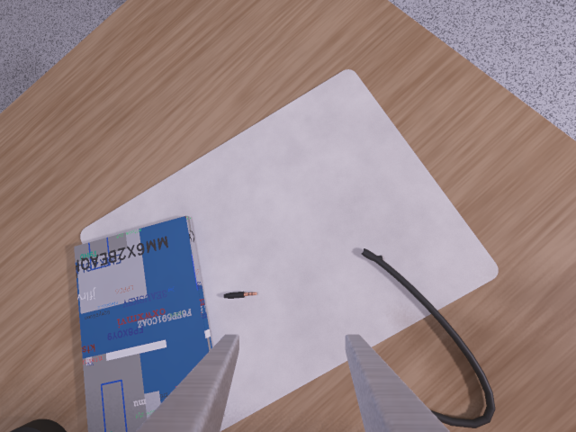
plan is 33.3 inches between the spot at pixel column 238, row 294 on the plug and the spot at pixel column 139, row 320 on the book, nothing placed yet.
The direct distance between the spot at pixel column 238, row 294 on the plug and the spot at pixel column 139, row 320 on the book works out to 4.5 inches.
